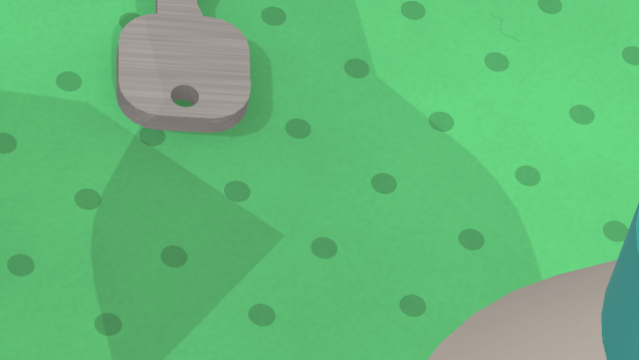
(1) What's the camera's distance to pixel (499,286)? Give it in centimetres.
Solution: It's about 40.9 centimetres away.
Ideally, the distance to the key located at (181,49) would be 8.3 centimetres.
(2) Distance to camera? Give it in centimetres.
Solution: Close to 42.2 centimetres.
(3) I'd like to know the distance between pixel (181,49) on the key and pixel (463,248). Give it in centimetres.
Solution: The distance is about 4.9 centimetres.
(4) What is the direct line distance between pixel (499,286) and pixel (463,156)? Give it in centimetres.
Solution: Close to 2.3 centimetres.
